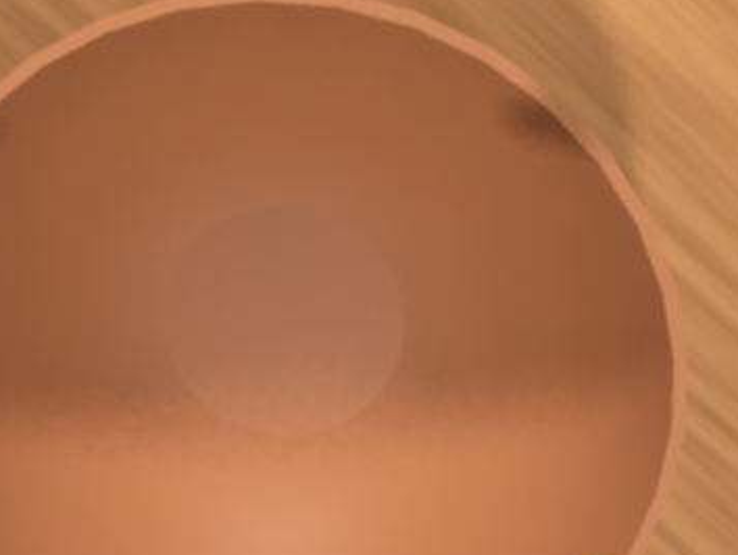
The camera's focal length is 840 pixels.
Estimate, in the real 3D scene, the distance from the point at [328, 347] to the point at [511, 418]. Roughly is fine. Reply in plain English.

approx 6 cm

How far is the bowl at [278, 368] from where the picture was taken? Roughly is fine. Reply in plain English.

Close to 28 cm.

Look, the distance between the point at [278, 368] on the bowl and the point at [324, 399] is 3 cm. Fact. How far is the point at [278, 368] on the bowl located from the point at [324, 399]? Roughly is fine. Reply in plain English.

According to the information above, 3 cm.

